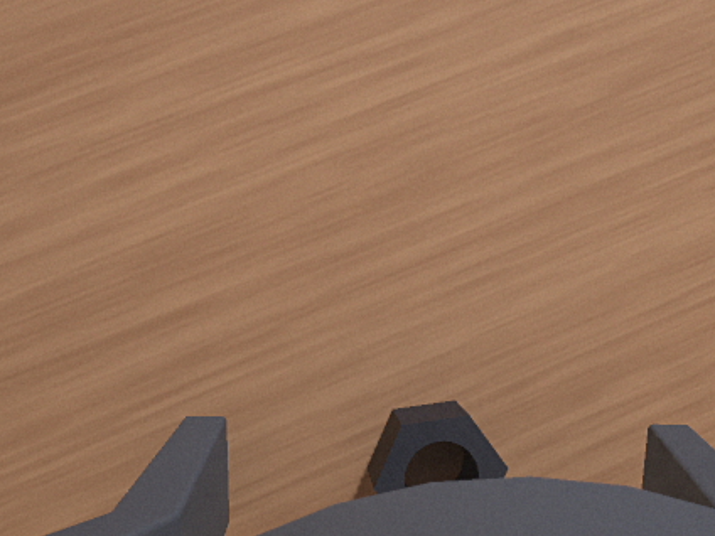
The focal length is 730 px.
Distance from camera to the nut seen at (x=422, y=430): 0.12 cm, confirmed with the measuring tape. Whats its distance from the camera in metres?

Roughly 0.116 meters. The 0.12 cm figure must have the wrong number or unit.

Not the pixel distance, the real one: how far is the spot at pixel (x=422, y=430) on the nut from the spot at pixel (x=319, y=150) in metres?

About 0.049 meters.

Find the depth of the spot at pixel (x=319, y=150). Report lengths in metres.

About 0.121 meters.

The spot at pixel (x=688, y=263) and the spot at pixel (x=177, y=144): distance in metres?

About 0.092 meters.

